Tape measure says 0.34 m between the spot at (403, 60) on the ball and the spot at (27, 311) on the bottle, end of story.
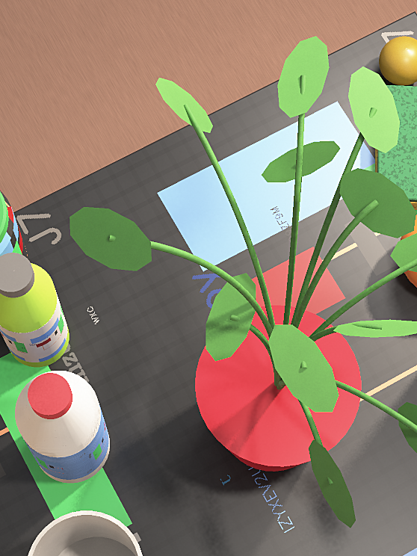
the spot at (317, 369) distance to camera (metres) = 0.69
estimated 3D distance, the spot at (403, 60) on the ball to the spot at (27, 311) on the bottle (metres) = 0.34
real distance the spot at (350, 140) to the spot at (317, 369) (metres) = 0.36
